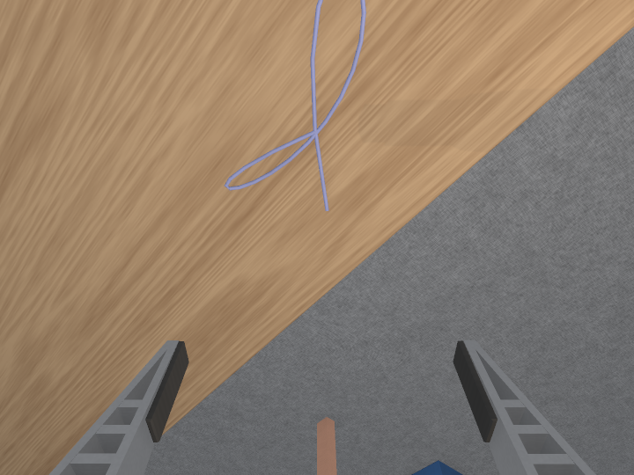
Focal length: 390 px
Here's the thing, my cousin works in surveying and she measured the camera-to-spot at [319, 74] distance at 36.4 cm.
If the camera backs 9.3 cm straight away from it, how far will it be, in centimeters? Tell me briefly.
It works out to 45.7 cm.
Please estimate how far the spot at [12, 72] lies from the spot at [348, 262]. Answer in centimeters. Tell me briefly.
It comes to 38.3 cm.
